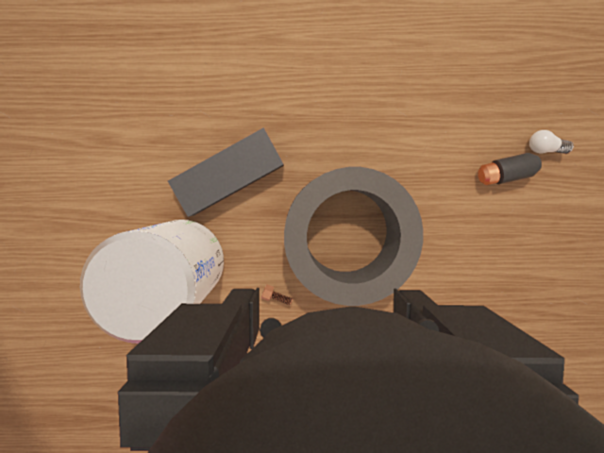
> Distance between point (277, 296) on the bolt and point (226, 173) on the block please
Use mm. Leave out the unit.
120
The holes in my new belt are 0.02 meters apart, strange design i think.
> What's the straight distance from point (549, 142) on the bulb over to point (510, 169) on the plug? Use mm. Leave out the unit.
42
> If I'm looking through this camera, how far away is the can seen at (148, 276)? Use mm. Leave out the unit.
242
